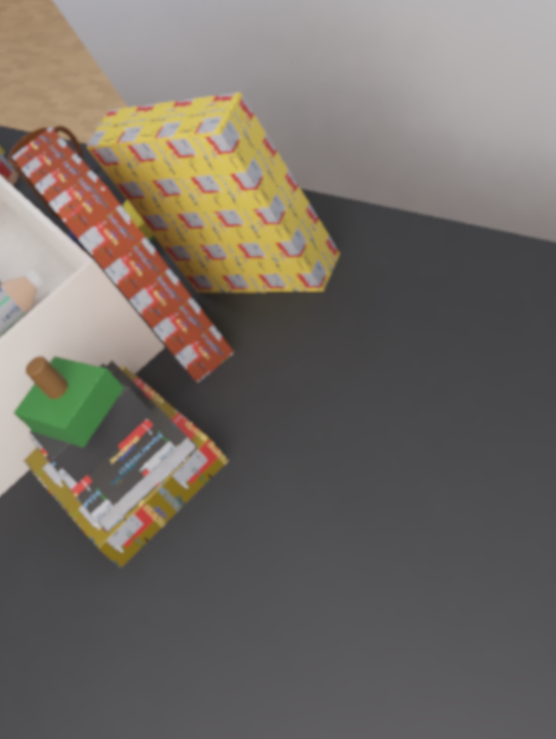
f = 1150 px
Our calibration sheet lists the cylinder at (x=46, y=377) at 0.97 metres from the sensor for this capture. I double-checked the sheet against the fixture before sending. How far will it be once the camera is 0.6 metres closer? 0.37 metres
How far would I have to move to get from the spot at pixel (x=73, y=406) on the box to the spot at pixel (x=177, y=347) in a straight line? 0.14 metres
